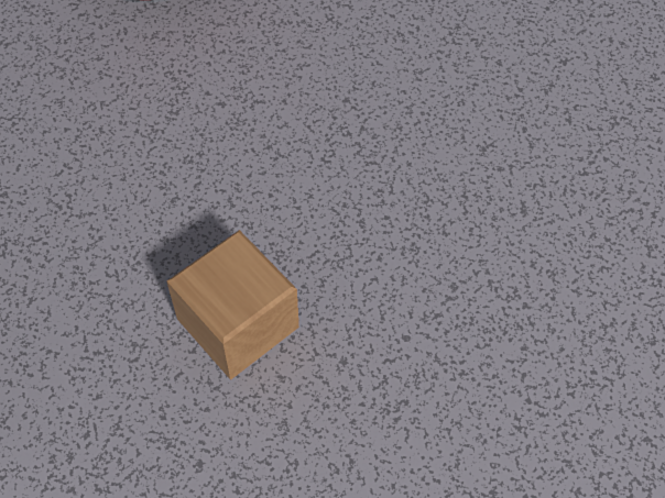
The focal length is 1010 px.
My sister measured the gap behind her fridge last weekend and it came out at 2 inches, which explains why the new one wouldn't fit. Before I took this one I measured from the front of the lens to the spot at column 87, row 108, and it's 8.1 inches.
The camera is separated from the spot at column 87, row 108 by 8.1 inches.
